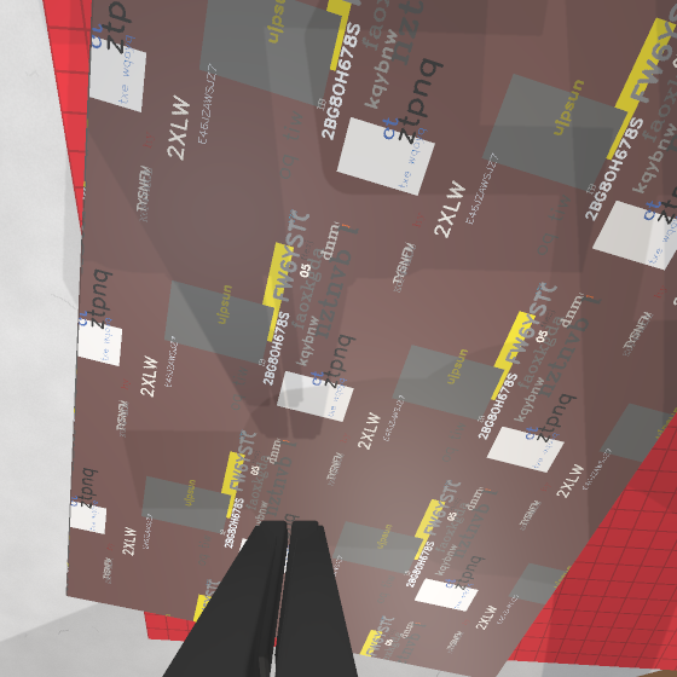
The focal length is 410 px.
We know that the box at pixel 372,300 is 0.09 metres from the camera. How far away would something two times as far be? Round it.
0.18 metres

